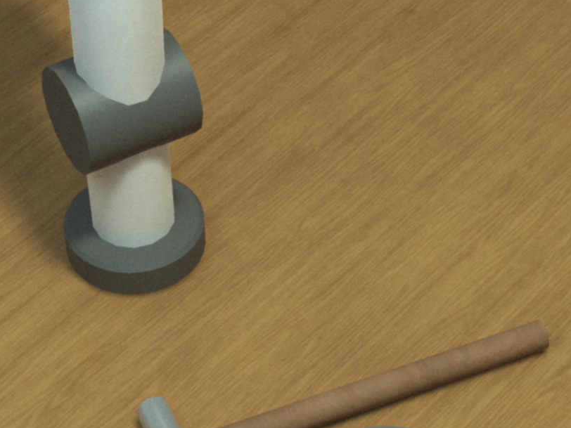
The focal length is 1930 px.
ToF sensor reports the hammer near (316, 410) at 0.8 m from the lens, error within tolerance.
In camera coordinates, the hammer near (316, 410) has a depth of 0.8 m.
